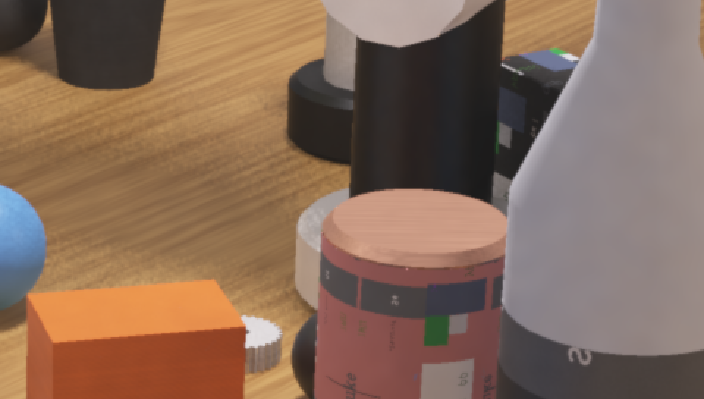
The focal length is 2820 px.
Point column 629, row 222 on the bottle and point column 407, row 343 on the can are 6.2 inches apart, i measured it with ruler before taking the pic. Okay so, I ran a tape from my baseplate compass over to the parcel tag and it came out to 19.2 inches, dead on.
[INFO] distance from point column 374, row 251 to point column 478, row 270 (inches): 1.1
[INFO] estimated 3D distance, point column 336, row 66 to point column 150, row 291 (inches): 9.4
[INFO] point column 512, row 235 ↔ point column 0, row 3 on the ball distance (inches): 21.3
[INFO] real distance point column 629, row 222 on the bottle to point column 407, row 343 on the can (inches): 6.2
